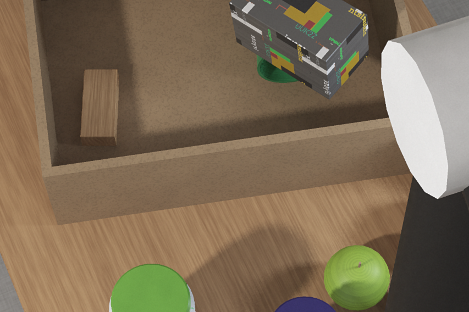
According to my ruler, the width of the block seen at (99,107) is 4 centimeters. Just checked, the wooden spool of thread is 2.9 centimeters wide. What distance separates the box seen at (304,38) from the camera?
128 centimeters
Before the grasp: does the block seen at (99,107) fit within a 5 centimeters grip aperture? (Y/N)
Y
